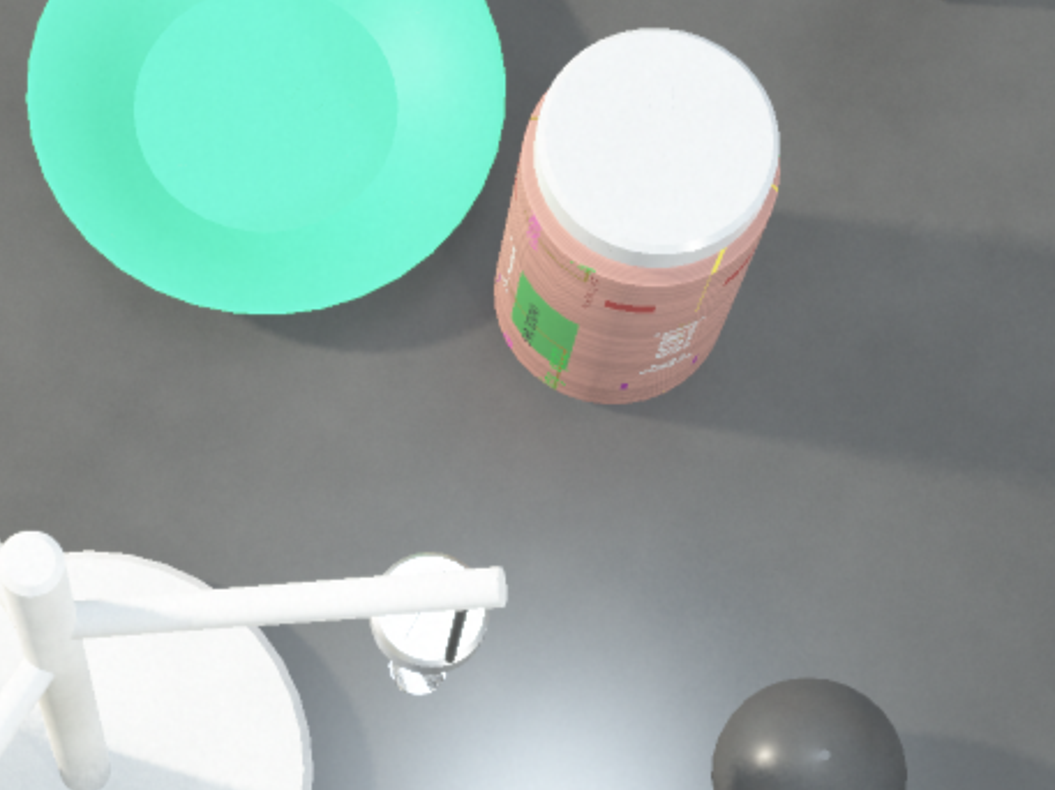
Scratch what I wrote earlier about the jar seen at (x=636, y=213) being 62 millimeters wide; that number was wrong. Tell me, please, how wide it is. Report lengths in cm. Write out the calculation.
Distance from the camera ≈ 90.9 cm
Edge pixels: (518, 177), (750, 254)
Span in pixels = sqrt((750 - 518)^2 + (254 - 177)^2) = 244 px
Focal length ≈ 3240 px
Physical span = distance from the camera * span in pixels / focal length = 90.9 * 244 / 3240 = 6.8 cm
